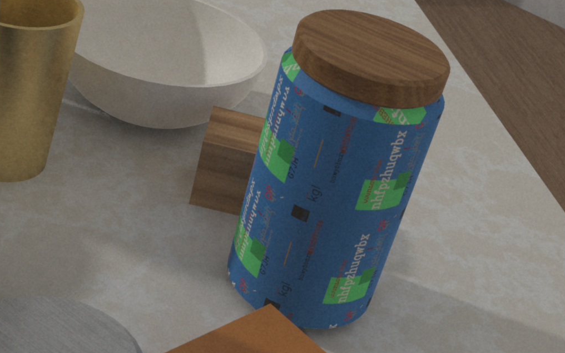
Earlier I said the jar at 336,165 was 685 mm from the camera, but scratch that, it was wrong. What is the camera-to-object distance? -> The jar at 336,165 is at a depth of 430 mm.
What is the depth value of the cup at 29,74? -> Seen from the camera, the cup at 29,74 lies at a depth of 493 mm.
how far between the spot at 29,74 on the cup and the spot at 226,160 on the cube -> The straight-line distance between the spot at 29,74 on the cup and the spot at 226,160 on the cube is 121 mm.
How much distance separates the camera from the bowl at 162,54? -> Measured from the camera, the bowl at 162,54 is 685 mm away.
